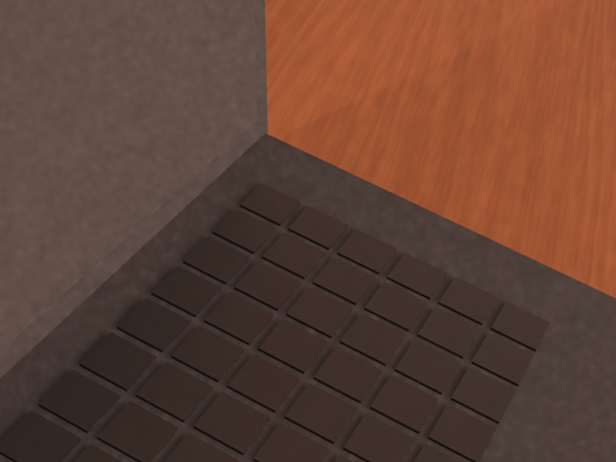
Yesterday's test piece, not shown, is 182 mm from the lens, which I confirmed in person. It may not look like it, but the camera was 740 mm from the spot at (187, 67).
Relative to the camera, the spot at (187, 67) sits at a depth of 740 mm.
